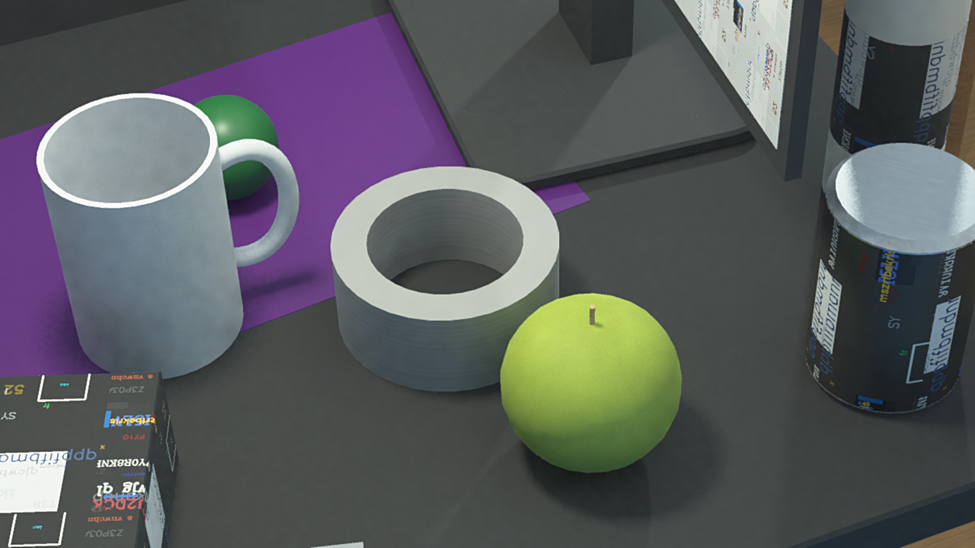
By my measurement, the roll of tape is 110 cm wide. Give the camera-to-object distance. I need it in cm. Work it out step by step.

110 cm can't be right, so I'll go by the picture.
Actual size: about 10.7 cm
Edge pixels: (334, 279), (558, 279)
Size in the image = 558 - 334 = 224 px
Focal length: about 1920 px
Distance from the camera = focal length * actual size / size in the image = 1920 * 10.7 / 224 = 91.7 cm
